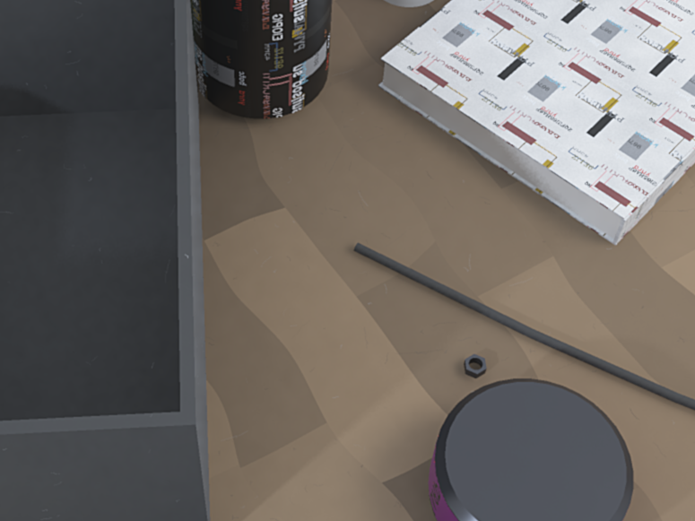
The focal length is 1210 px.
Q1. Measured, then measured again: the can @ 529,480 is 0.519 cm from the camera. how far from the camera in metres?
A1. About 0.519 m, going by the photo. Is 0.519 cm a typo?

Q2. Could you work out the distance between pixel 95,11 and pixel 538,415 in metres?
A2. 0.293 m

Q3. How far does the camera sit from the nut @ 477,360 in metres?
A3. 0.588 m

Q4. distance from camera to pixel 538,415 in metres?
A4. 0.537 m

